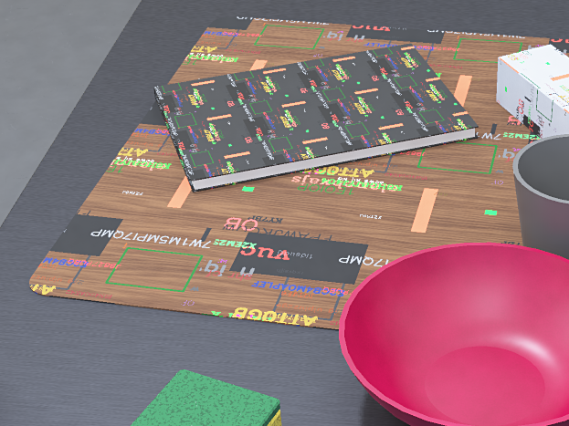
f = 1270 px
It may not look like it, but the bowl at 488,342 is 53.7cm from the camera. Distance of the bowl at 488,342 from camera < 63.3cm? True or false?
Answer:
True.
